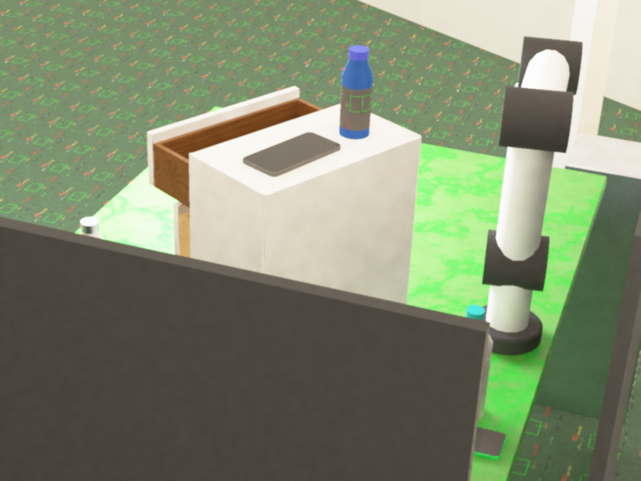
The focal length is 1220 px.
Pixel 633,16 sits 5.26 metres from the camera.
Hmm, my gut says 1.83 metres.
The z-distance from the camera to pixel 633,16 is 5.26 metres.
